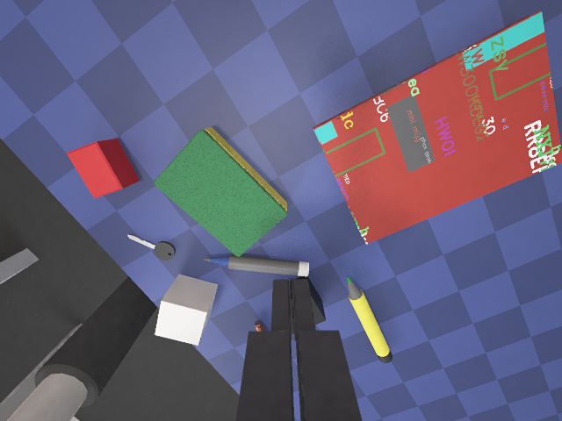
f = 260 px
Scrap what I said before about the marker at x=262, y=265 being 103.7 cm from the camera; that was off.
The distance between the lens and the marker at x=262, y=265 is 29.9 cm.
